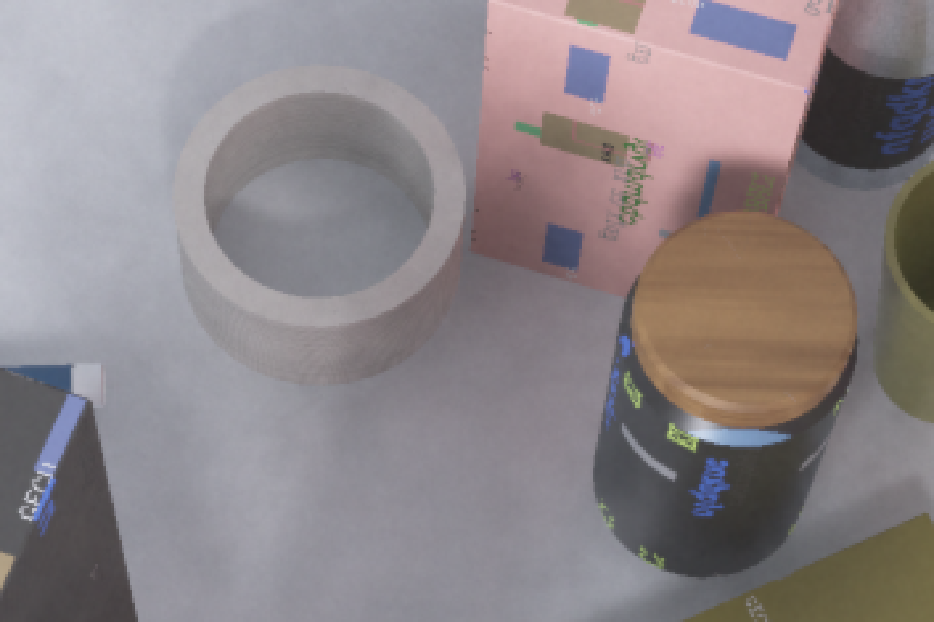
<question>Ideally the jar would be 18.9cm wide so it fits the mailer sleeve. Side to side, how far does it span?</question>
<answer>About 6.9cm.</answer>
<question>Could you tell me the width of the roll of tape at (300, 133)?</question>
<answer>About 9.3cm.</answer>
